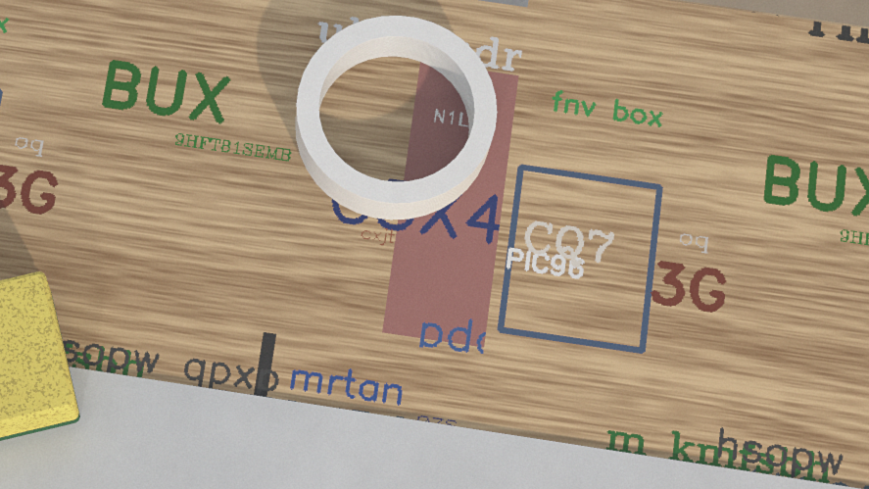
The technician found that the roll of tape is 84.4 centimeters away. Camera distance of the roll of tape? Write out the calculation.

Distance = 84.4 cm (given)
There's nothing to calculate: the depth is 84.4 cm.
